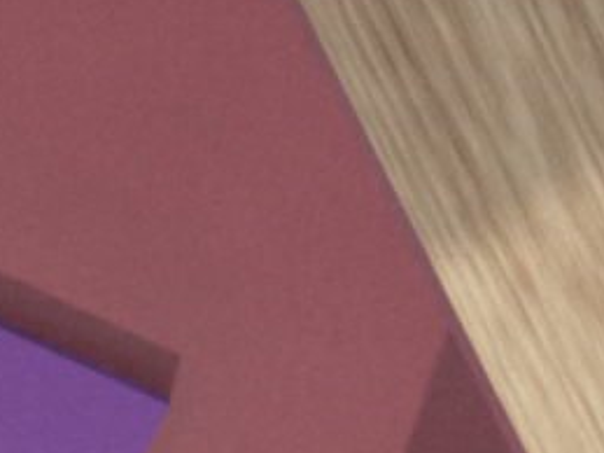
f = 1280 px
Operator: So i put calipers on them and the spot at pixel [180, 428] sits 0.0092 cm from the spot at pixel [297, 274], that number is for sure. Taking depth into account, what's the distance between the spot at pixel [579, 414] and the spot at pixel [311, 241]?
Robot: 72.3 cm
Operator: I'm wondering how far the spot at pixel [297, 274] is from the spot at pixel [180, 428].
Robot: That 0.0092 cm doesn't fit this picture. I'd estimate 2.9 cm.
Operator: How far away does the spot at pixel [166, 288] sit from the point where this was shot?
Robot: 18.5 cm
